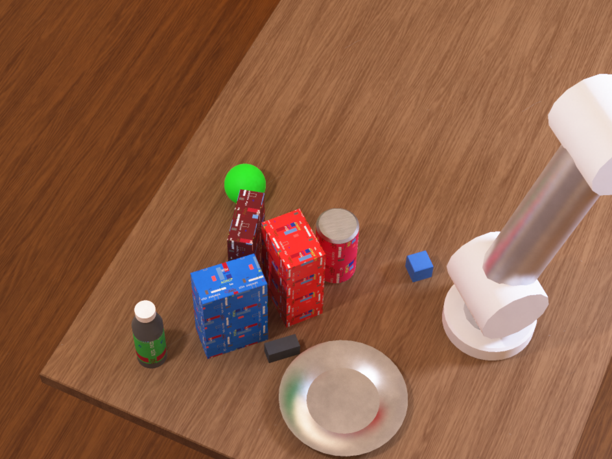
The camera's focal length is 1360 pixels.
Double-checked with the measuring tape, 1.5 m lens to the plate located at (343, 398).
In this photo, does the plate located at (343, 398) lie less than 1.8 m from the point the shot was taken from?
Yep.

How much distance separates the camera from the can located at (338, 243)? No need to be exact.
The depth is 1.5 m.

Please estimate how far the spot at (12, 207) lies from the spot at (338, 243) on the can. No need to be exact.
1.1 m

